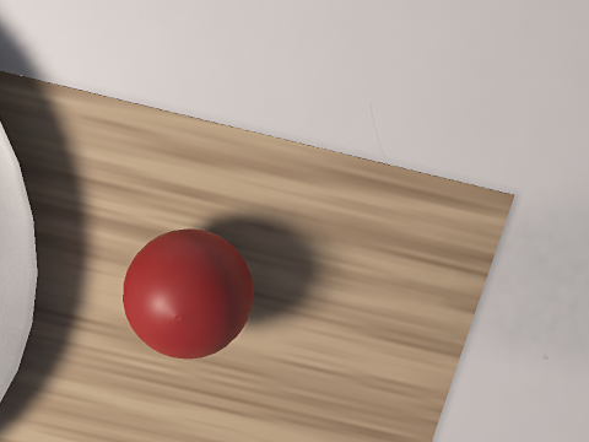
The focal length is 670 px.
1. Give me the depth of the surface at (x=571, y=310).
24.8 centimeters
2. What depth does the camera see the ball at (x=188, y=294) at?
20.1 centimeters
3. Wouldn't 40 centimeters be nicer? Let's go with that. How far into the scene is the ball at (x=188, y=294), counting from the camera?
20.1 centimeters
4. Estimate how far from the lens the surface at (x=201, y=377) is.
25.3 centimeters
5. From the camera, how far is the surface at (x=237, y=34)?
22.3 centimeters
